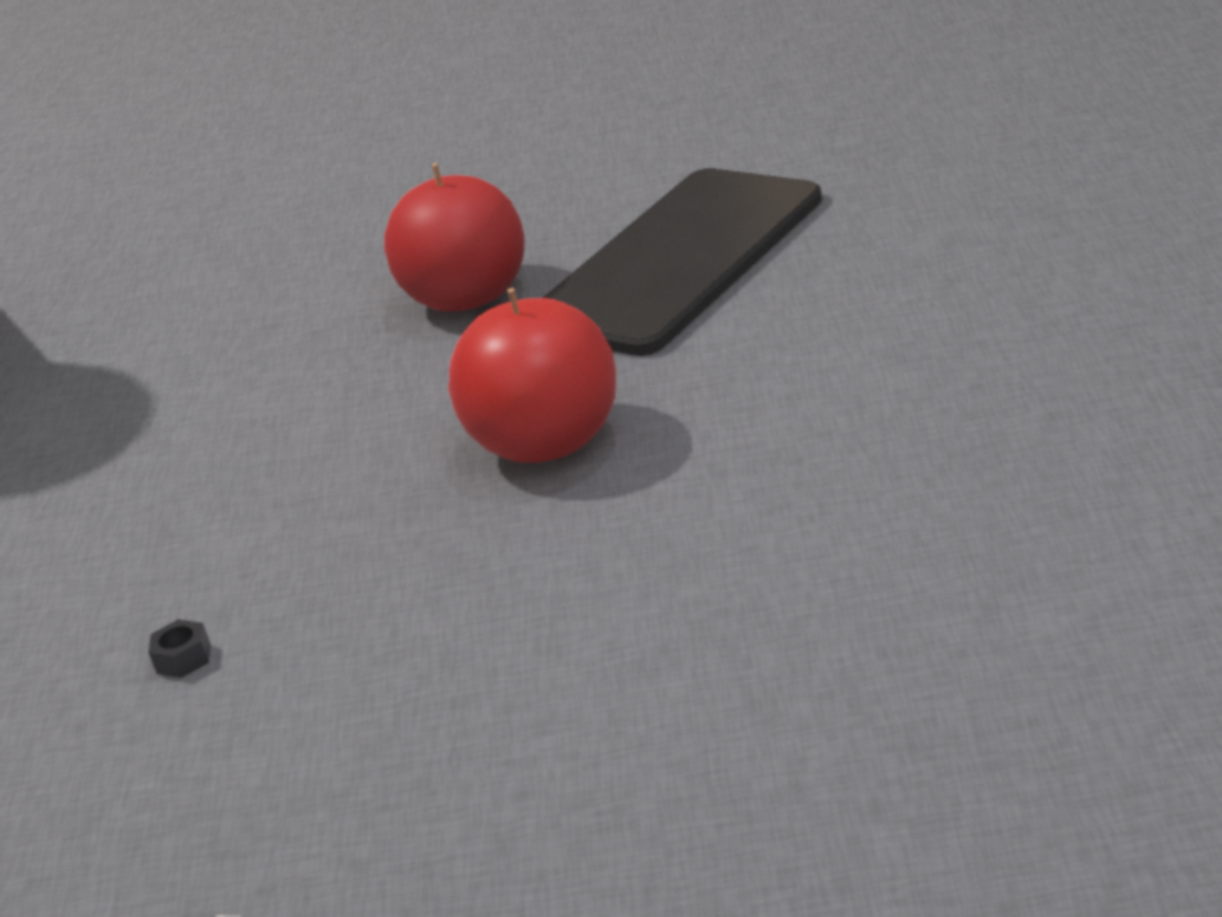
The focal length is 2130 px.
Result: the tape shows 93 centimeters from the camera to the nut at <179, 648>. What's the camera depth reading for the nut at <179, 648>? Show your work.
Depth = 93.0 cm (from the question)
There's nothing to calculate: the depth is 93.0 cm.
